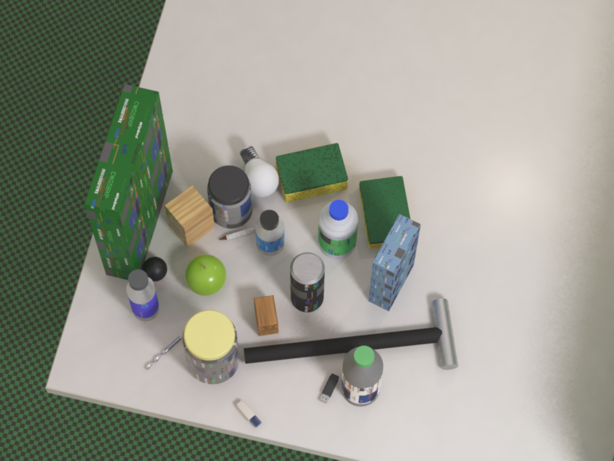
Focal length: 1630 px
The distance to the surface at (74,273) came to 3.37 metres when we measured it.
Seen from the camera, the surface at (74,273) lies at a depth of 3.37 metres.
